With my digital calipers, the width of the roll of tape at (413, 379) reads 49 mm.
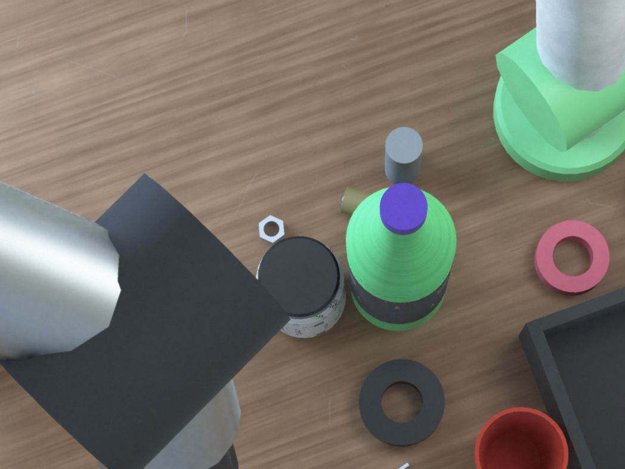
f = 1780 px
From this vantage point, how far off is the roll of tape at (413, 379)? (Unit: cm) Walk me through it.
Actual size = 4.9 cm, as given
Edges: (359, 403), (444, 403)
Size in pixels = 444 - 359 = 85 px
Depth = focal length × actual size / size in pixels = 1780 × 4.9 / 85 = 102.6 cm
